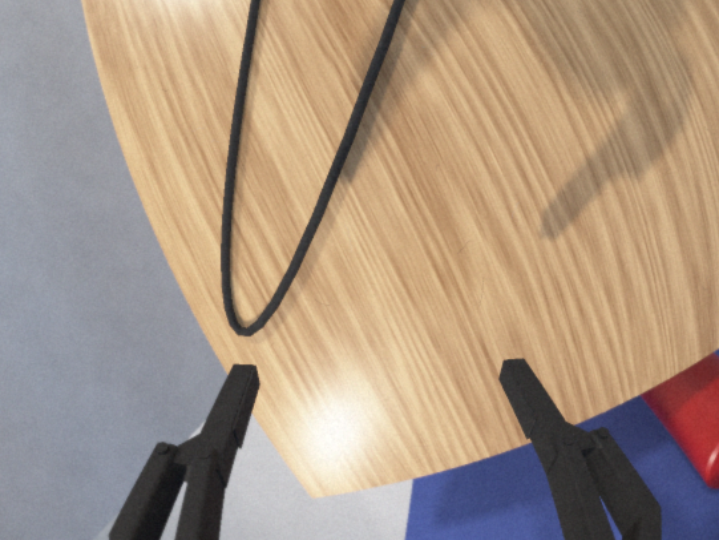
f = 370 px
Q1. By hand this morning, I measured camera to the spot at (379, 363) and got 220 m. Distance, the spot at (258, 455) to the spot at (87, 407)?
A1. approx. 826 millimetres

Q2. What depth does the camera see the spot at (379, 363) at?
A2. 220 m can't be right. It looks like about 220 millimetres.

